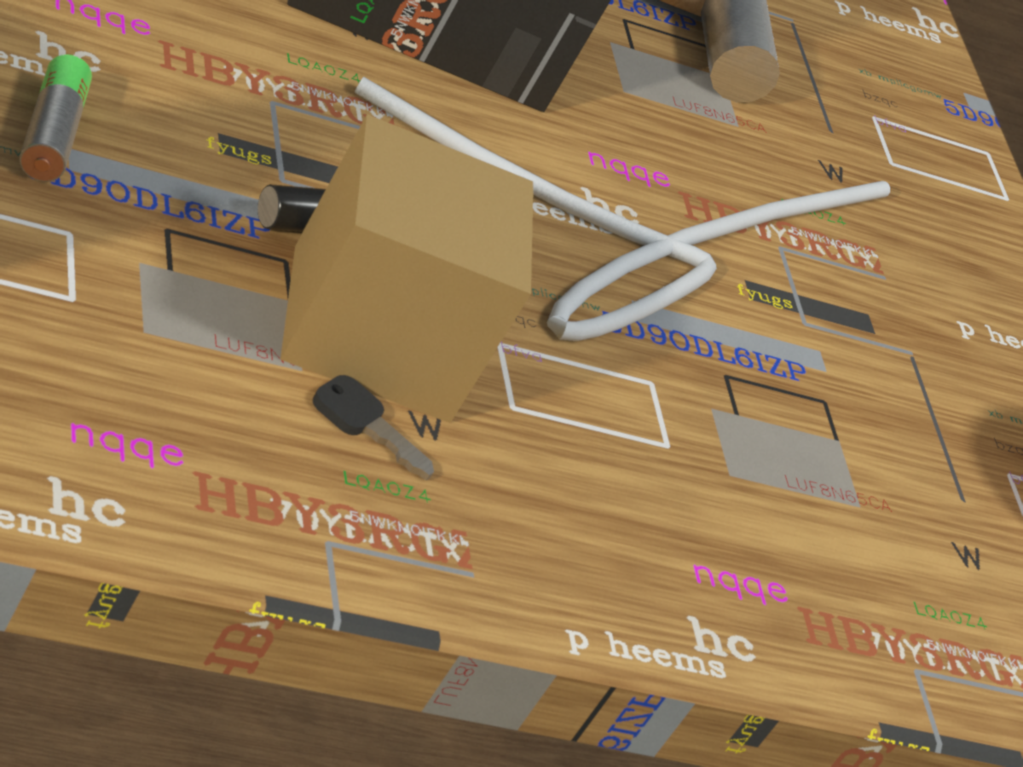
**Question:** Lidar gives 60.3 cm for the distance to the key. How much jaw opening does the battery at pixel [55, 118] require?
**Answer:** 1 cm.

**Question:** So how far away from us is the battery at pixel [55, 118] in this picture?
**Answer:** 61.6 cm.

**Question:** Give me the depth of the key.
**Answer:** 60.3 cm.

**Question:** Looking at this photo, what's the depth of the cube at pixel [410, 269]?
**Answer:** 59.1 cm.

